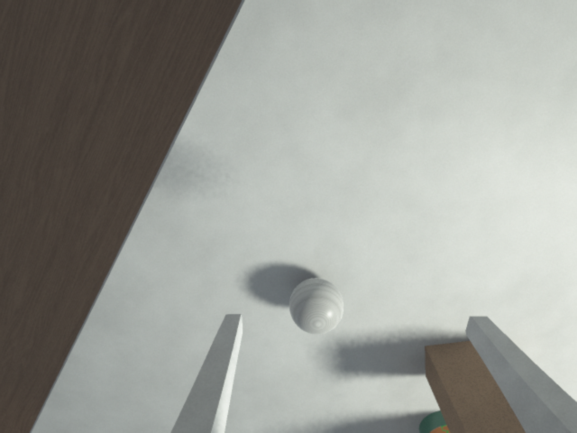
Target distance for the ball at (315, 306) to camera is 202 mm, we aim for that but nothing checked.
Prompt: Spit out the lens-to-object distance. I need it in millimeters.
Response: ~234 mm.

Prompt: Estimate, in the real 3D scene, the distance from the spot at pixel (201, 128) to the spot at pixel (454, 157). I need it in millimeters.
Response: ~180 mm.

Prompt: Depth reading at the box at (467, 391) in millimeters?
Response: ~248 mm.

